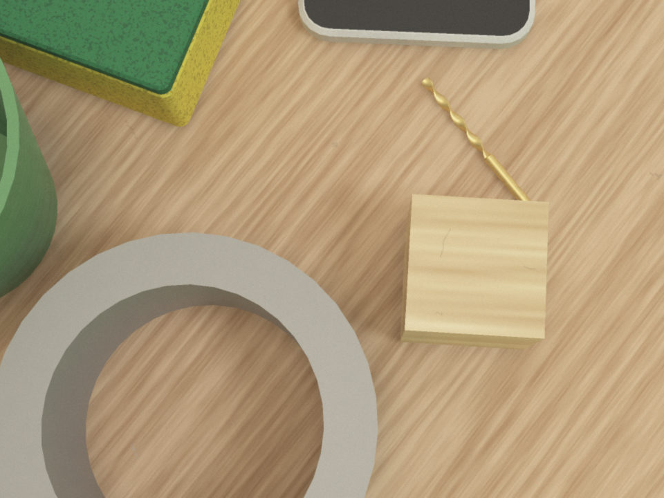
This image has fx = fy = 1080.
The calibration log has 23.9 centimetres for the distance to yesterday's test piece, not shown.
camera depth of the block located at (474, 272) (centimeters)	30.6
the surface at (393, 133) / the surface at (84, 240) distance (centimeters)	10.6
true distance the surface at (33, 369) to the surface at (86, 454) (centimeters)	5.2
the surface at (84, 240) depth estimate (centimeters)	35
